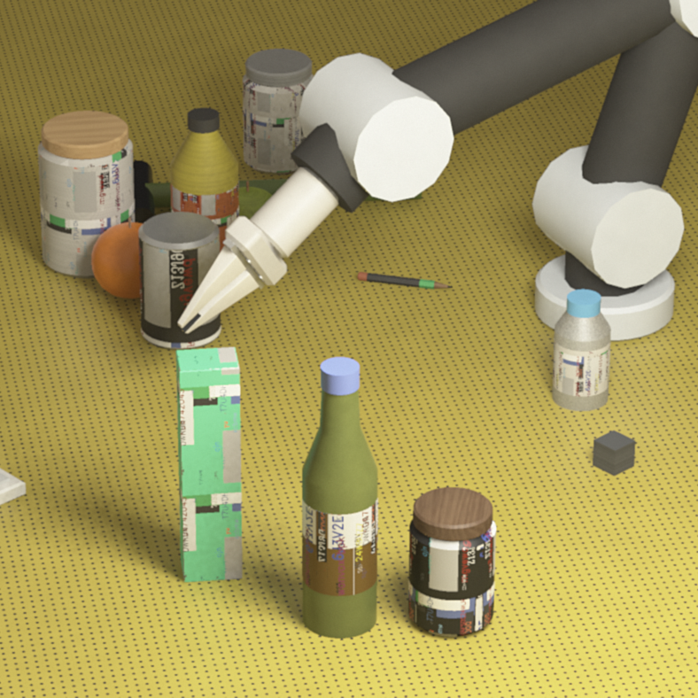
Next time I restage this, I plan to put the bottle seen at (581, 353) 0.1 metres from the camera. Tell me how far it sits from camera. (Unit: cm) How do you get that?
Real span ≈ 4.9 cm
Endpoints: (553, 349), (609, 351)
Apparent span = √((609 - 553)² + (351 - 349)²) = 56 px
Focal length ≈ 3560 px
Depth = focal length × real span / apparent span = 3560 × 4.9 / 56 = 311.5 cm
